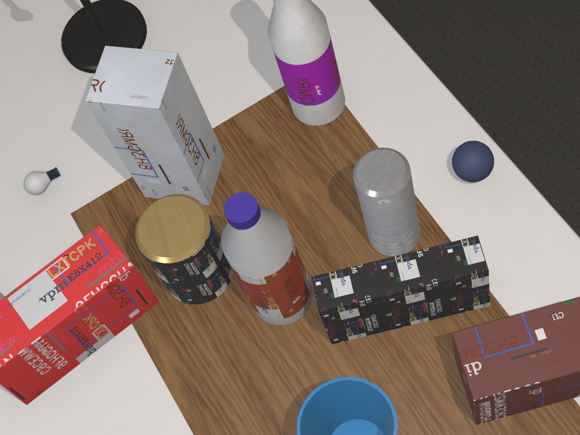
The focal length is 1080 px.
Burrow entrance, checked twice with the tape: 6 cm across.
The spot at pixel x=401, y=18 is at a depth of 204 cm.
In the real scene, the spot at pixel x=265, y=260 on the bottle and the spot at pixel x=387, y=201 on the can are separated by 13 cm, point to point.
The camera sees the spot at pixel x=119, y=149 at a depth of 109 cm.
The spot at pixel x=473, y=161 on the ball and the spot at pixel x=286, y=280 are 23 cm apart.
